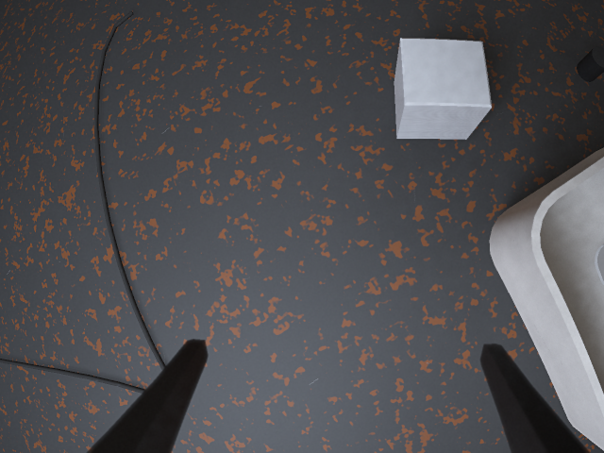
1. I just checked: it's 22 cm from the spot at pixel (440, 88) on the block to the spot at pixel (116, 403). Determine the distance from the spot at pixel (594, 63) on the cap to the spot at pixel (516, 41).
4 cm
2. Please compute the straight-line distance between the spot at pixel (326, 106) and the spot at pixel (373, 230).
Straight line: 6 cm.
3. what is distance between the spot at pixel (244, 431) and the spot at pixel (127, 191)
It comes to 14 cm.
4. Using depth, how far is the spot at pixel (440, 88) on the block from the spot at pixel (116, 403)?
That's given as 22 cm.
